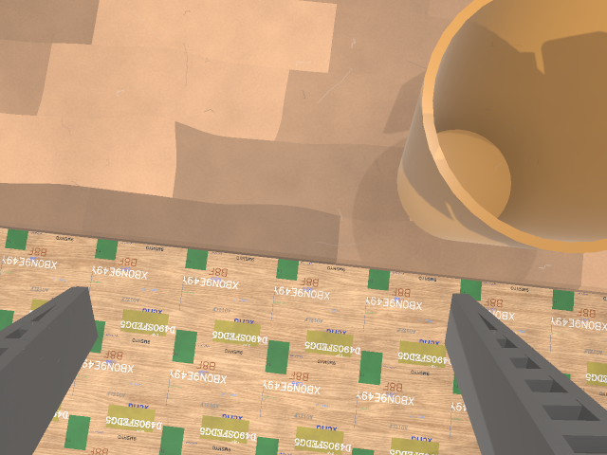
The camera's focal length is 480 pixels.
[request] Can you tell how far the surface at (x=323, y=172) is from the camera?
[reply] 23.2 centimeters
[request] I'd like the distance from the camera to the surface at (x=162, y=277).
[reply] 113.4 centimeters
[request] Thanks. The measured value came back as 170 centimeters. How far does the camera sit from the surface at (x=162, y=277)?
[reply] 170 centimeters
